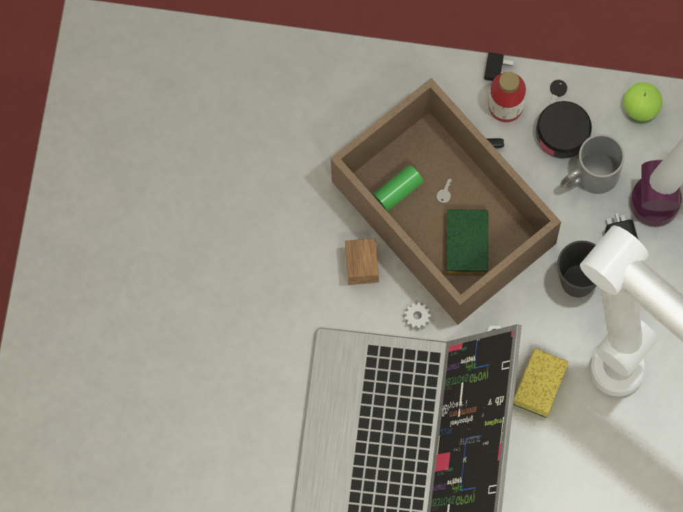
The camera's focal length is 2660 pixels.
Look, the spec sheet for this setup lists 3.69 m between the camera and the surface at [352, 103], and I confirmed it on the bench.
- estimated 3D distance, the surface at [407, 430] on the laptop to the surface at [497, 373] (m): 0.17
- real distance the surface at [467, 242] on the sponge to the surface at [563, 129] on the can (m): 0.21
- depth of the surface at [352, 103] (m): 3.69
